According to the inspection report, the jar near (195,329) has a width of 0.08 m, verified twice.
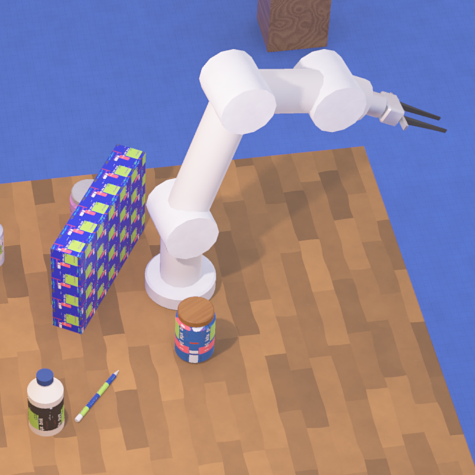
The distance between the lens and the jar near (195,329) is 4.2 m.
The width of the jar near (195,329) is 0.08 m.
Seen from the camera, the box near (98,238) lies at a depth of 4.25 m.
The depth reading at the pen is 4.21 m.
